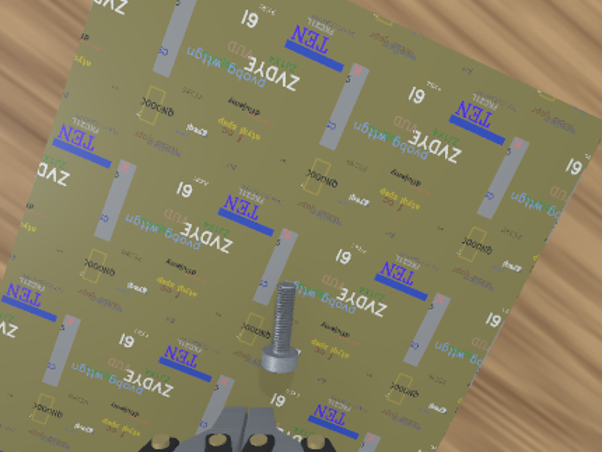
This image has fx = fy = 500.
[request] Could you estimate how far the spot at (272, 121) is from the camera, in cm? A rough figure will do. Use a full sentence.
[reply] The spot at (272, 121) is at a depth of 15 cm.
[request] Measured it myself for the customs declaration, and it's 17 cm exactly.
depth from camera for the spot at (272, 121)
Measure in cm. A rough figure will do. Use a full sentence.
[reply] The camera depth at the spot at (272, 121) is 17 cm.
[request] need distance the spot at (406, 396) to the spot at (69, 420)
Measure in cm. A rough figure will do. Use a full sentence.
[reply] A string stretched from the spot at (406, 396) to the spot at (69, 420) would measure 13 cm.
